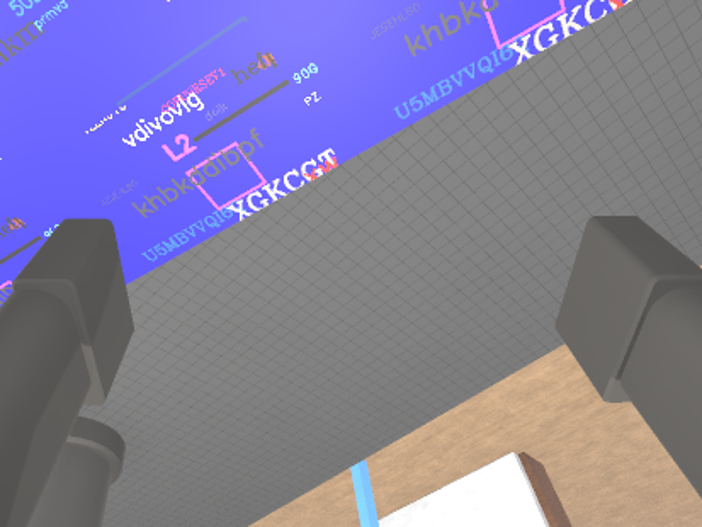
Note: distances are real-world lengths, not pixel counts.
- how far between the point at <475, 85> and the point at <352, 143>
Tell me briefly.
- 0.069 m
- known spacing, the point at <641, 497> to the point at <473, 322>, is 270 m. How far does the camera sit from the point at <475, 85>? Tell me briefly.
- Roughly 0.281 m.
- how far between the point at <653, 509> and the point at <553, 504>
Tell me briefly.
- Straight line: 0.827 m.
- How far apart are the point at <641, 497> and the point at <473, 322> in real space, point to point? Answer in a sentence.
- 270 m can't be right. It looks like about 2.223 m.
